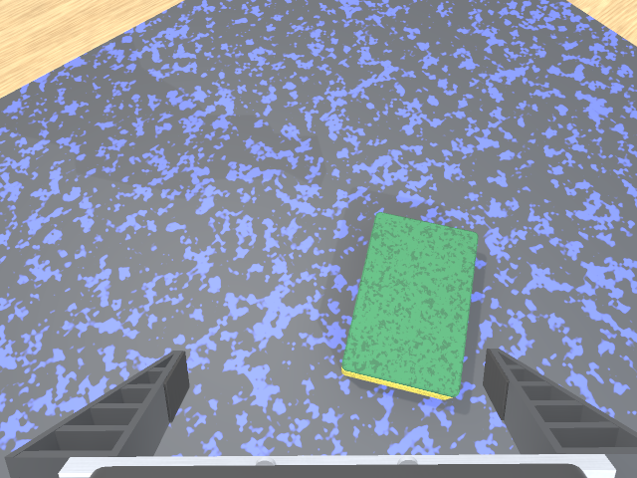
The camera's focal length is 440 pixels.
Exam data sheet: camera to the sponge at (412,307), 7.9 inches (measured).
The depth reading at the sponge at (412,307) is 7.9 inches.
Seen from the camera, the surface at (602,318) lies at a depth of 8.5 inches.
